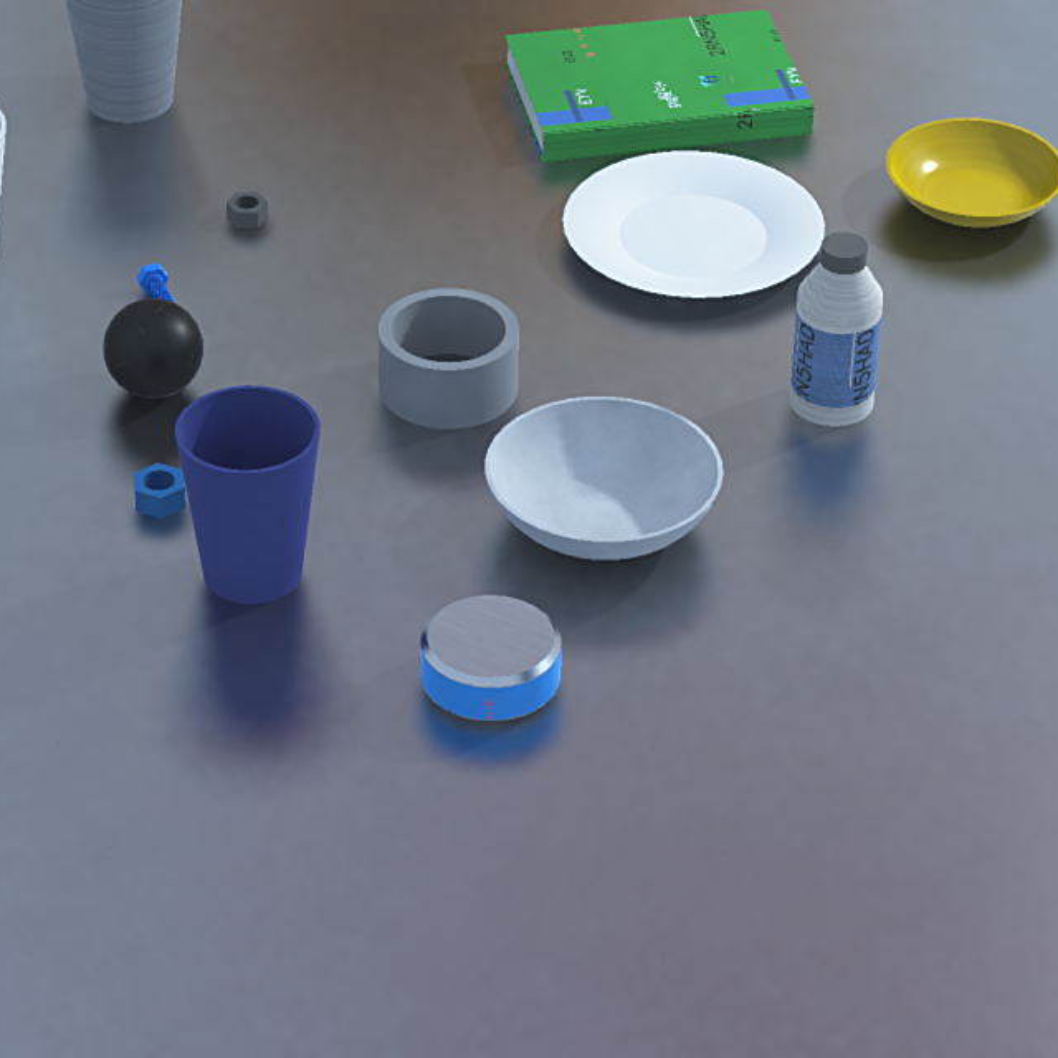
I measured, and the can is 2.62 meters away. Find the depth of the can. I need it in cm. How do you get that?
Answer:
Distance from the camera = 262.0 cm (as stated)
There's nothing to calculate: the depth is 262.0 cm.
